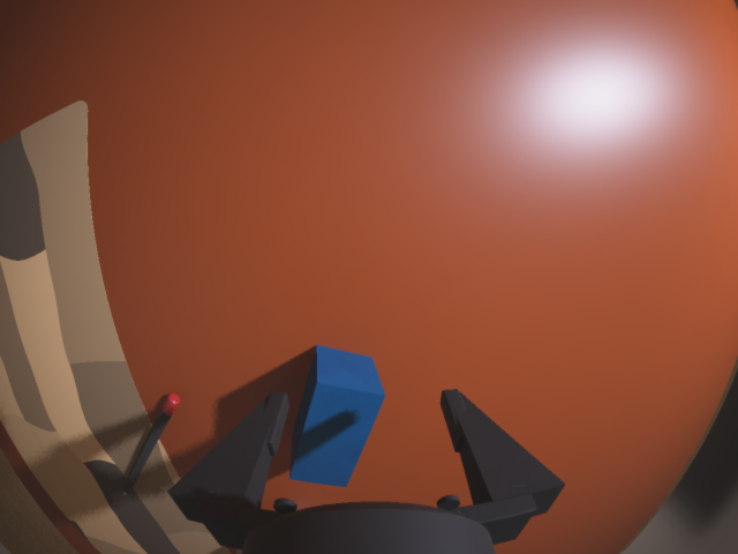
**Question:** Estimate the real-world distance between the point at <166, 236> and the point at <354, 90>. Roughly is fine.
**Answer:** 12 cm

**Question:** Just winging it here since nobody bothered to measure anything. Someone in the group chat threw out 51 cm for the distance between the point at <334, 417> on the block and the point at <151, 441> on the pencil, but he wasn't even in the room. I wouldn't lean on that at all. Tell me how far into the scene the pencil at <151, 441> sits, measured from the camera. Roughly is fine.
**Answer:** 16 cm

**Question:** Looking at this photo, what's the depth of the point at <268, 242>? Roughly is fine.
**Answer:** 15 cm

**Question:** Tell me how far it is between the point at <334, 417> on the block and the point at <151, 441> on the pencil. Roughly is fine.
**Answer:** 14 cm

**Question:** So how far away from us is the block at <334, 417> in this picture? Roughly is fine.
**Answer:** 14 cm

